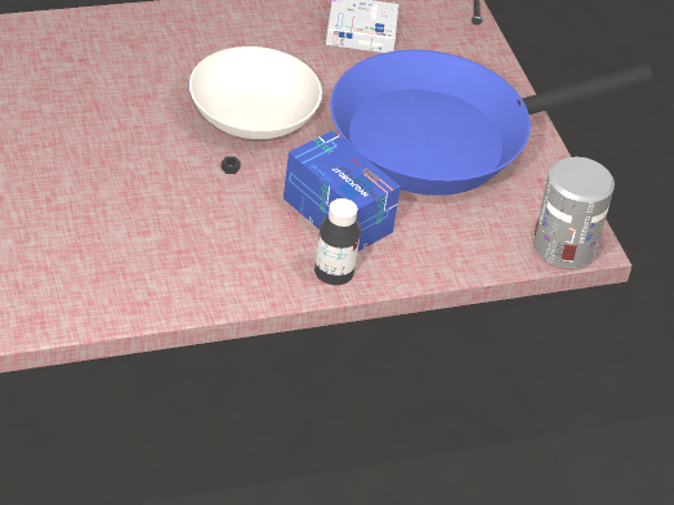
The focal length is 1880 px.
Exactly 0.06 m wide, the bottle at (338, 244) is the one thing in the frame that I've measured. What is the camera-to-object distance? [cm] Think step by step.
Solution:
True size ≈ 6.0 cm (given)
Opposite edges: (318, 238), (358, 244)
Size in the image = √((358 - 318)² + (244 - 238)²) = 40 px
Depth = focal length · true size / size in the image = 1880 · 6.0 / 40 = 282.0 cm
